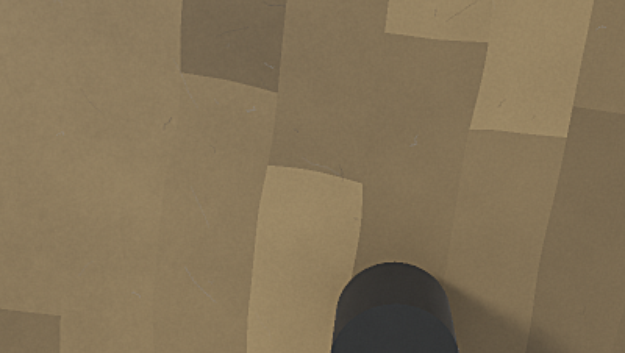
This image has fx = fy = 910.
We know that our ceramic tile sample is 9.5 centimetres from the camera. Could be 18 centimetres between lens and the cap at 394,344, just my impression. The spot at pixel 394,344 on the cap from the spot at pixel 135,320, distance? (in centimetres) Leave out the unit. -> 7.7
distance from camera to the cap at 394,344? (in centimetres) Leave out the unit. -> 21.7
